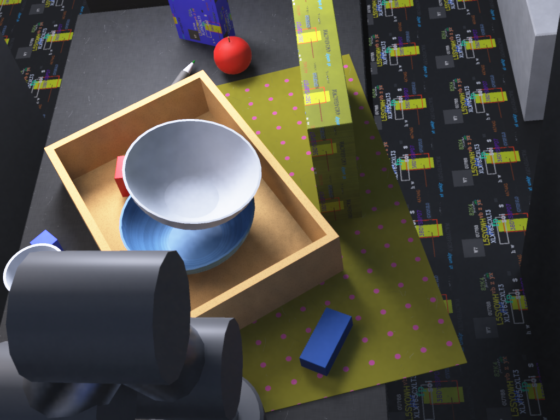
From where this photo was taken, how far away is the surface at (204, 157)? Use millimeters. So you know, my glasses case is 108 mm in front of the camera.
about 1166 mm
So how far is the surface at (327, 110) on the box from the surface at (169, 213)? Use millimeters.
about 256 mm
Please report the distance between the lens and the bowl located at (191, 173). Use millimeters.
about 1162 mm
